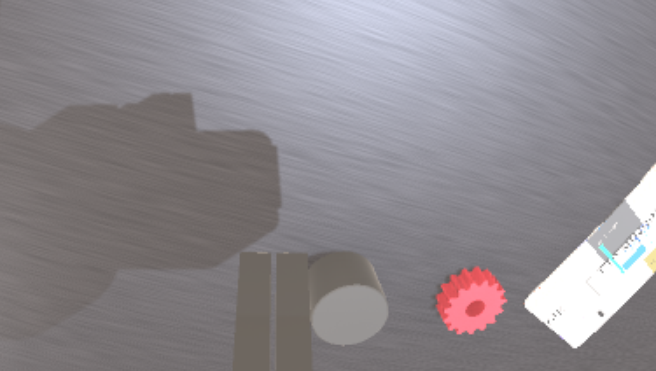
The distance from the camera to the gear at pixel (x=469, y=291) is 22 cm.
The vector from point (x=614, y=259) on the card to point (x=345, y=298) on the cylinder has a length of 13 cm.
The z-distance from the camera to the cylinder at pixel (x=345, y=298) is 19 cm.
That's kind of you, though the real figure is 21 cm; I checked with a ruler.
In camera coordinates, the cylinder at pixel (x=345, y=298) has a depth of 21 cm.
